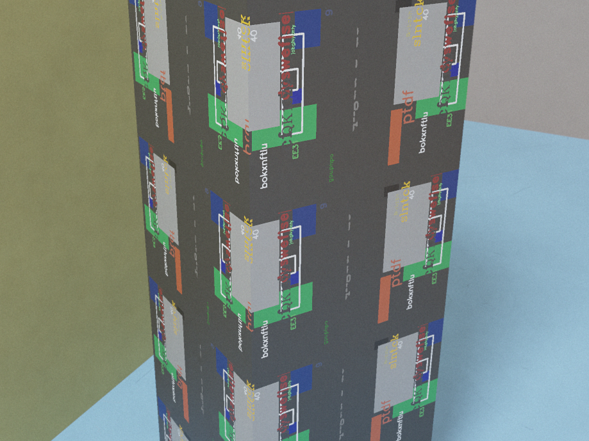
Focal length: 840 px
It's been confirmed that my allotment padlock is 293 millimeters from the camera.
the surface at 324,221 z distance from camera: 223 millimeters
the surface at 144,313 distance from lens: 374 millimeters
